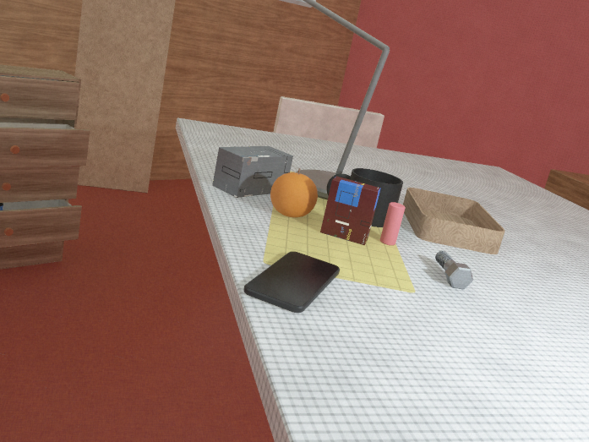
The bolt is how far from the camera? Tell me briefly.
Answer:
Looks like 0.801 m.
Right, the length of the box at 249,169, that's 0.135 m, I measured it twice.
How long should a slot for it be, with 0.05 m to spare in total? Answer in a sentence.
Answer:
That would be 0.185 m.
